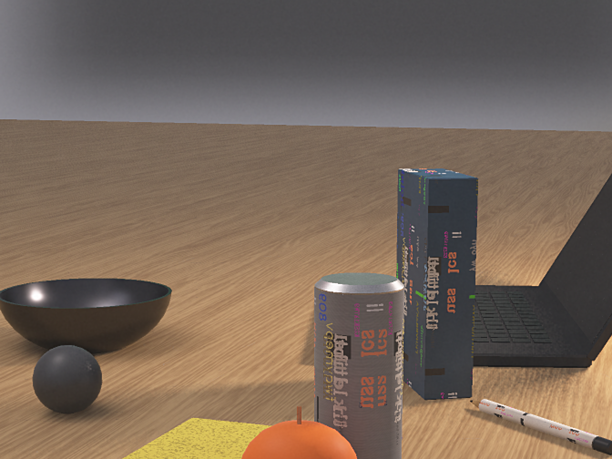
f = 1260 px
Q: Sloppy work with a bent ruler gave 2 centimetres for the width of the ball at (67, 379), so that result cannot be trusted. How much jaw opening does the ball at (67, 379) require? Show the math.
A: Depth ≈ 93.0 cm
Edges: (33, 379), (101, 379)
Apparent span = 101 - 33 = 68 px
Real span = depth × apparent span / focal length = 93.0 × 68 / 1260 = 5.0 cm
